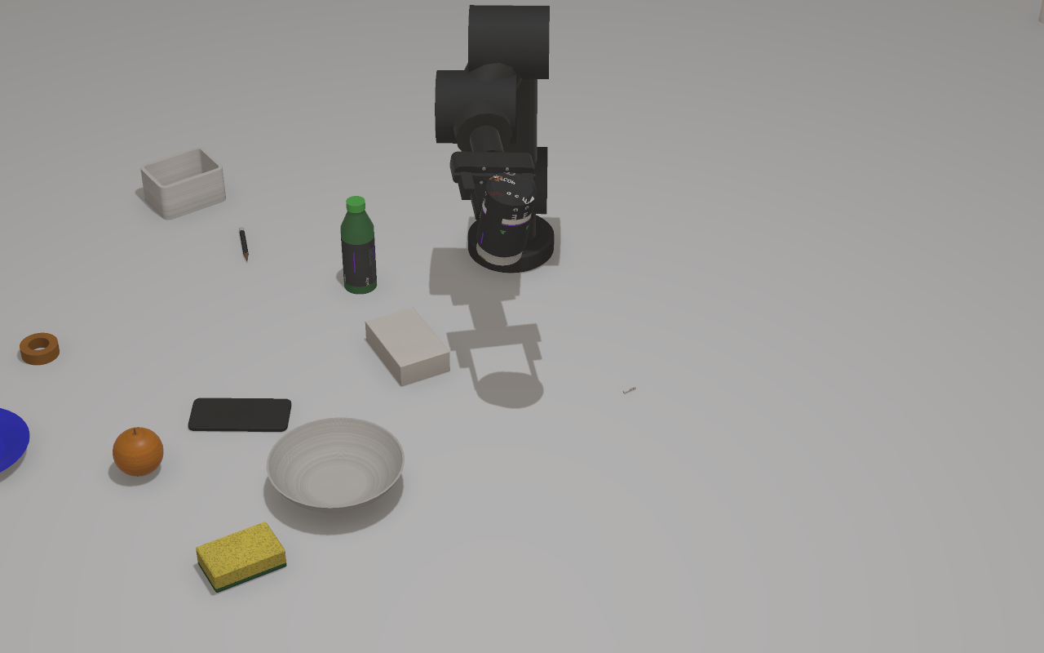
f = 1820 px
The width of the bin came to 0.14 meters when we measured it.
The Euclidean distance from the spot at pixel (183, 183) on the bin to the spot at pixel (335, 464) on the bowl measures 0.73 meters.
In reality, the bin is 0.14 meters wide.
